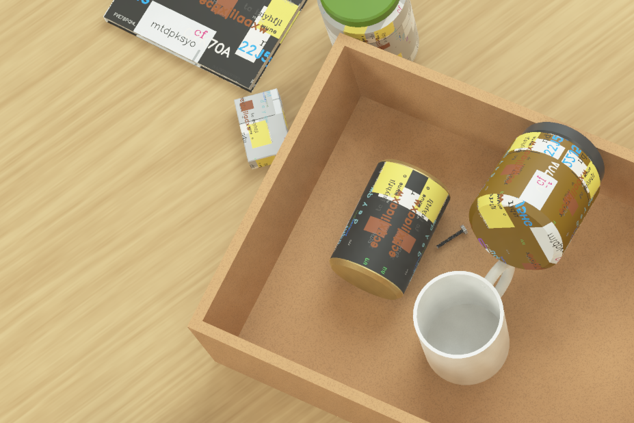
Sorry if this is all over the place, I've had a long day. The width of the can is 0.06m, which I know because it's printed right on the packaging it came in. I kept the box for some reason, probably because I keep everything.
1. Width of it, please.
0.06m
